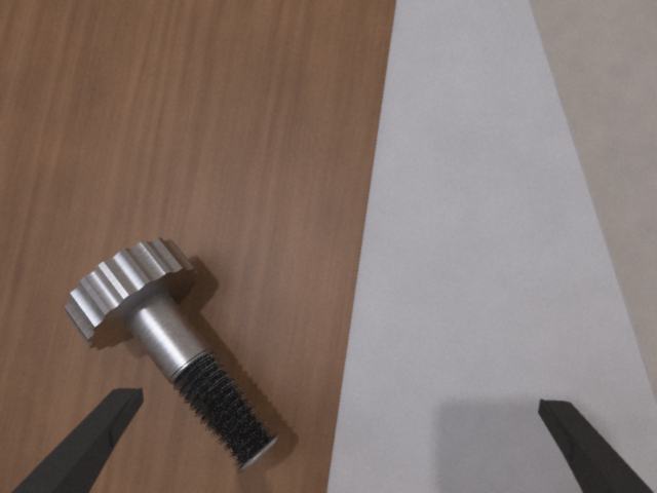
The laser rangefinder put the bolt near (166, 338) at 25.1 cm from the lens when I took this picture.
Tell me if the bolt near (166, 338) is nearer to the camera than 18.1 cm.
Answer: no
